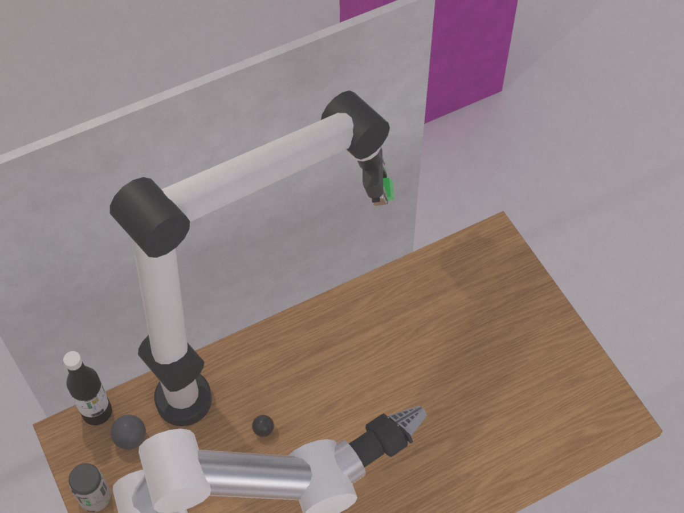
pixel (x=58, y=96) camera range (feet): 12.4
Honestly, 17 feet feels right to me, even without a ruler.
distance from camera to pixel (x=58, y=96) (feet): 12.4
